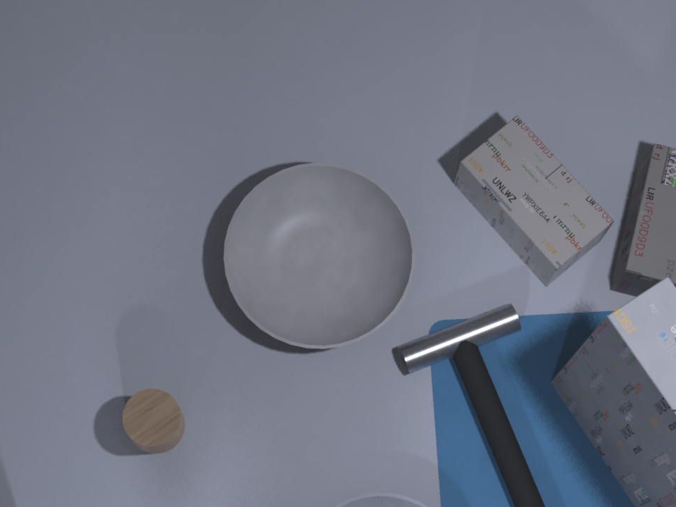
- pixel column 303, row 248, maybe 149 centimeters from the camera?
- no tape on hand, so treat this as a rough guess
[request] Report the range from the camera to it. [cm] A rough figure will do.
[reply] The depth of pixel column 303, row 248 is 153 centimeters.
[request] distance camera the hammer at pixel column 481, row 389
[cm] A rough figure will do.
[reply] The hammer at pixel column 481, row 389 has a depth from the camera of 148 centimeters.
